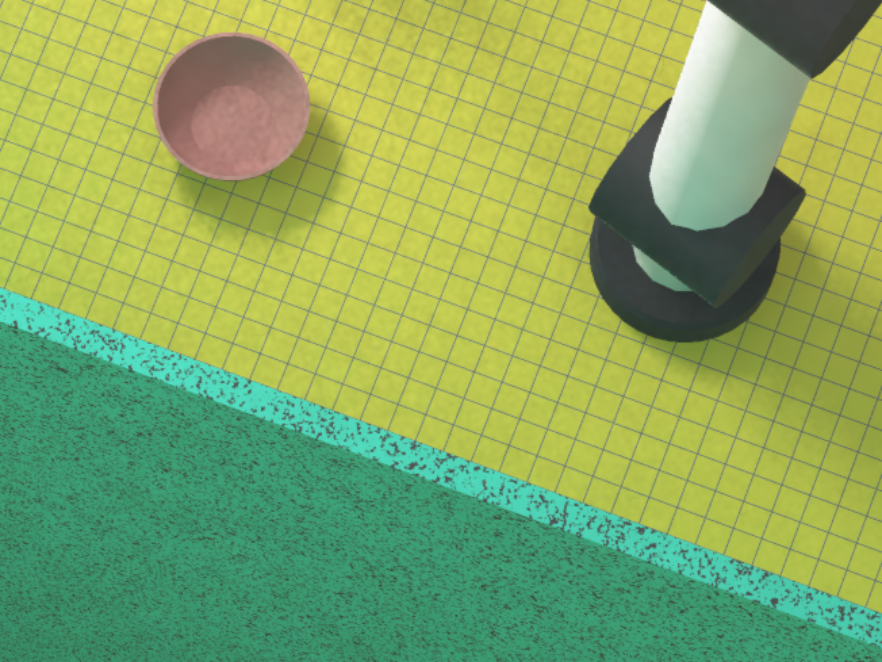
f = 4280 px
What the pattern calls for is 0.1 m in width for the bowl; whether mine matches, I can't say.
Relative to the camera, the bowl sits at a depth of 3.03 m.
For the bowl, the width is 0.11 m.
